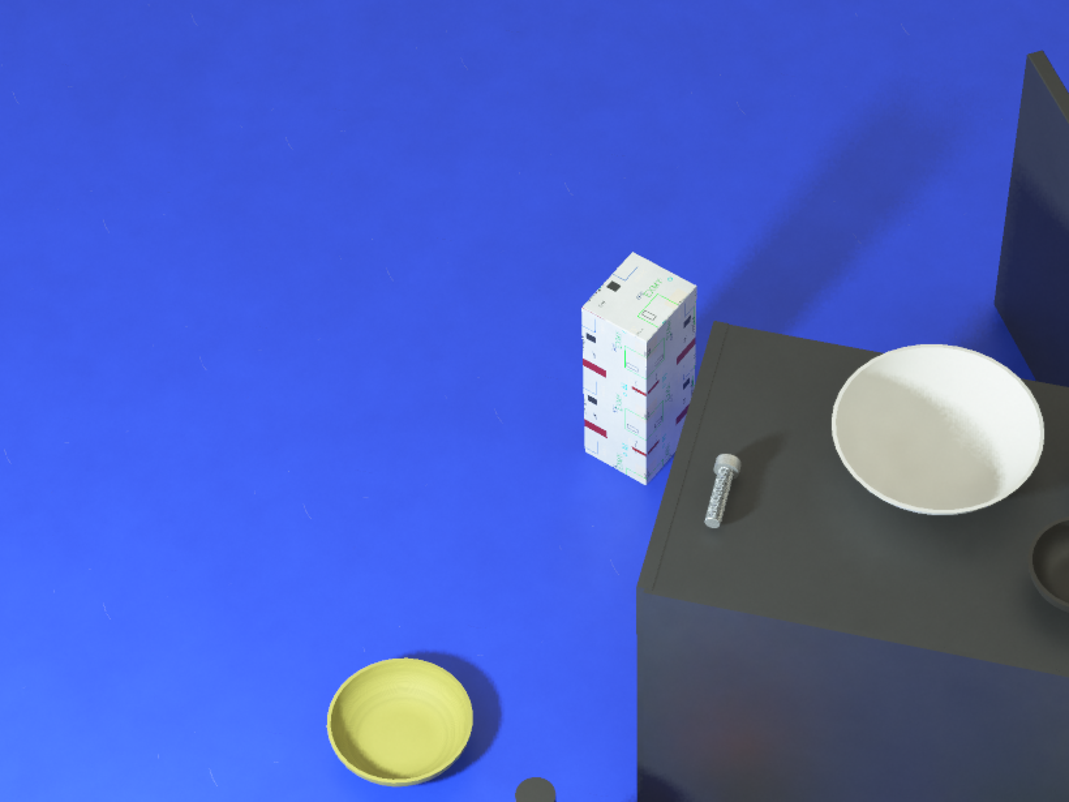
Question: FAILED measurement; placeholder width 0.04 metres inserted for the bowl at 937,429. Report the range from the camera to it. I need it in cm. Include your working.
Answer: Actual span ≈ 15.2 cm
Endpoints: (832, 429), (1043, 429)
Span in the image = 1043 - 832 = 211 px
Focal length ≈ 3230 px
Depth = focal length × actual span / span in the image = 3230 × 15.2 / 211 = 232.7 cm
